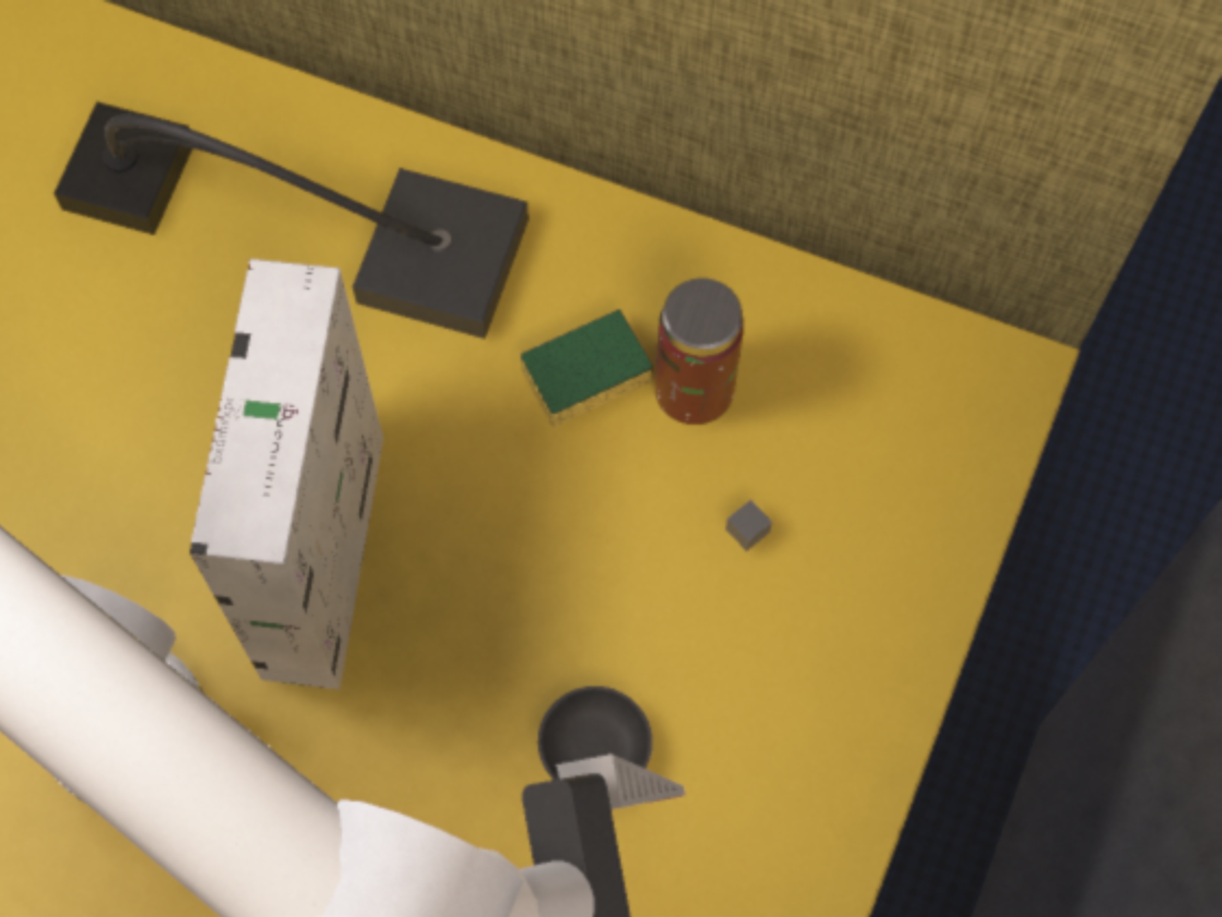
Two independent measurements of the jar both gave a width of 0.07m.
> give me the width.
0.07m
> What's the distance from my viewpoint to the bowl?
1.7m
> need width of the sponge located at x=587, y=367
0.07m
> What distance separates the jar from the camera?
1.67m
